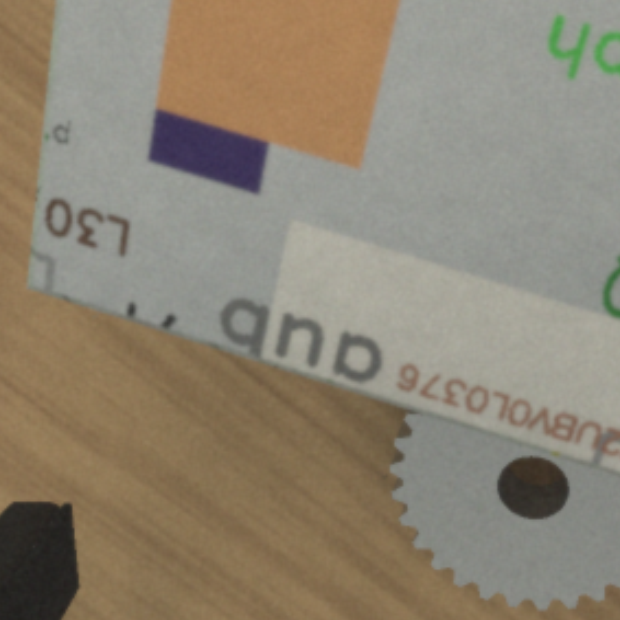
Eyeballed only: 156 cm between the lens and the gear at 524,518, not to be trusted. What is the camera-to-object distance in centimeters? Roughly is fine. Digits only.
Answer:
15
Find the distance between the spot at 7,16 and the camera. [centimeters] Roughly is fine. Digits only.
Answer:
15
